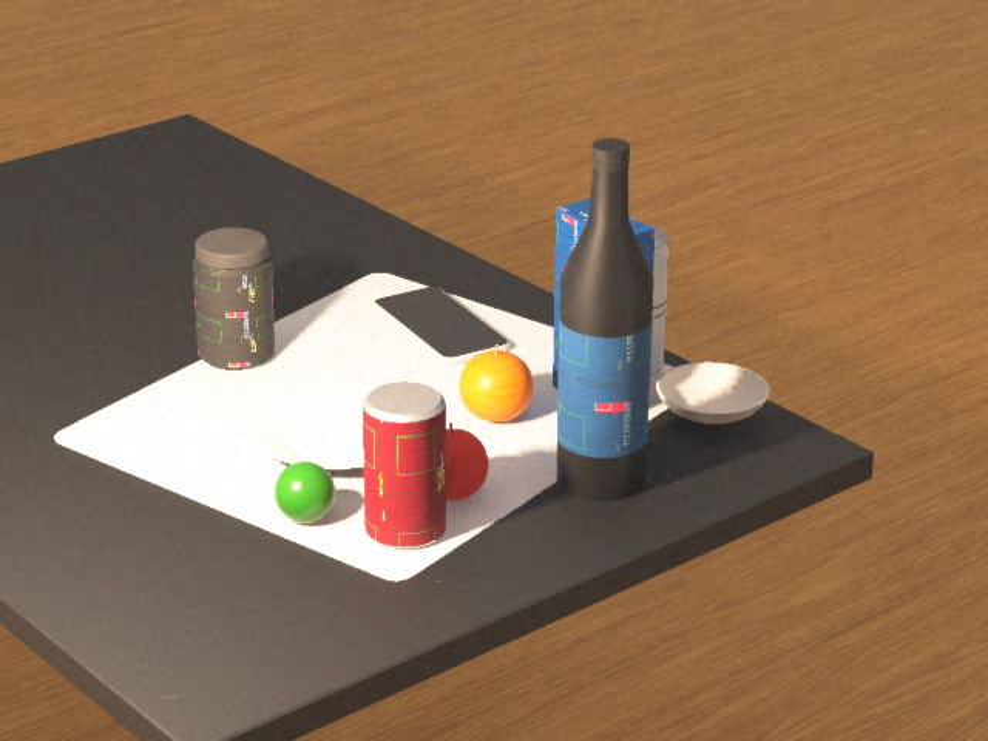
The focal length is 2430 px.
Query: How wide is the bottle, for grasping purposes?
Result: Around 0.08 m, I'd say.
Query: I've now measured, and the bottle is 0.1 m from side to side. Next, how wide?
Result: According to the information above, 0.1 m.
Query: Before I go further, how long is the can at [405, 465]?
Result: It's 0.18 m long.
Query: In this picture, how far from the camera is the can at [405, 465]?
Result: The camera is 2.54 m from the can at [405, 465].
